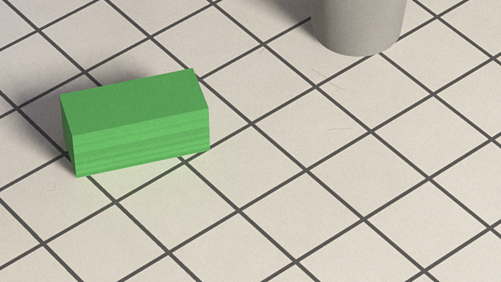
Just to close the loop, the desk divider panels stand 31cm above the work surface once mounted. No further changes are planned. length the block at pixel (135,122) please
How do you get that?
Distance ≈ 102.1 cm
Edges: (64, 137), (208, 107)
Apparent size = sqrt((208 - 64)^2 + (137 - 107)^2) = 147 px
Focal length ≈ 1960 px
True size = distance * apparent size / focal length = 102.1 * 147 / 1960 = 7.7 cm
